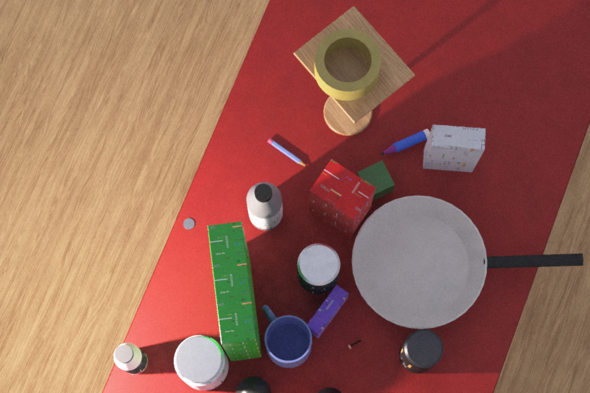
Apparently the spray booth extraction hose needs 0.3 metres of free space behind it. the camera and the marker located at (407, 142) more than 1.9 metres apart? yes
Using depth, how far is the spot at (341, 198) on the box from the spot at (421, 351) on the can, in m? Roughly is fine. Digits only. 0.3
